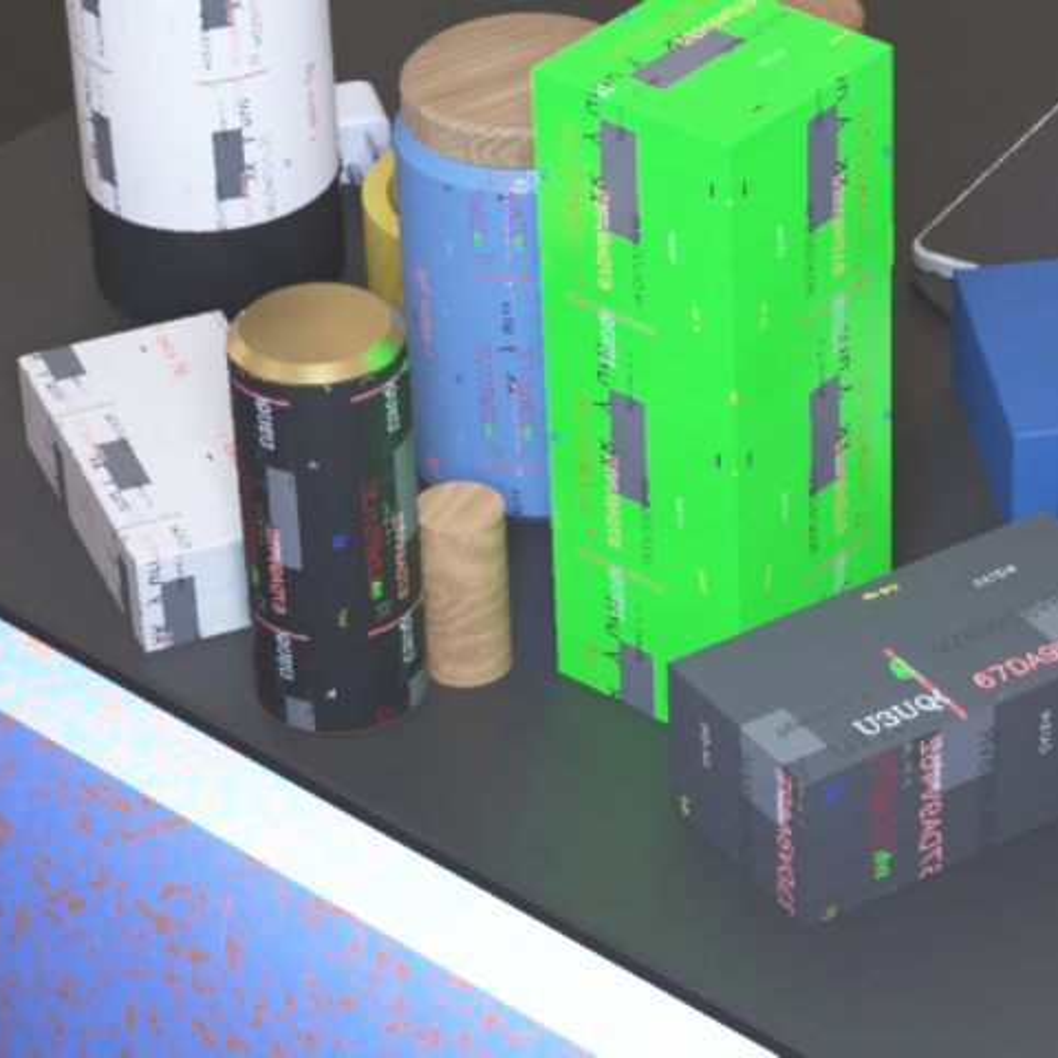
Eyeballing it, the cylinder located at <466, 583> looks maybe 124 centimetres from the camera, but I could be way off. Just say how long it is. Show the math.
Depth: about 152.8 cm
Edge pixels: (459, 483), (472, 684)
Size in the image = sqrt((472 - 459)^2 + (684 - 483)^2) = 201 px
Focal length: about 5010 px
Actual size = depth * size in the image / focal length = 152.8 * 201 / 5010 = 6.1 cm
